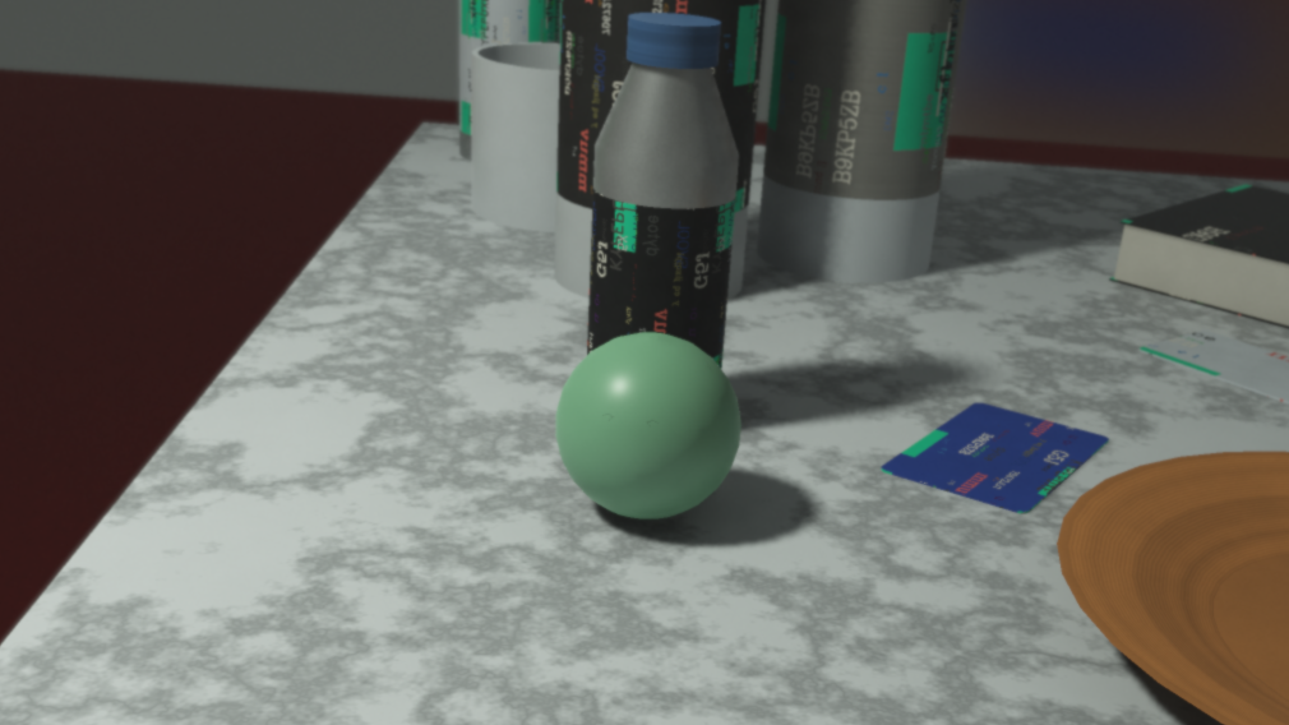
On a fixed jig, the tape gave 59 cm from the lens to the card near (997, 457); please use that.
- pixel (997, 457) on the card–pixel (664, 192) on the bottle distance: 17.1 cm.
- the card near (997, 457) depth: 59 cm.
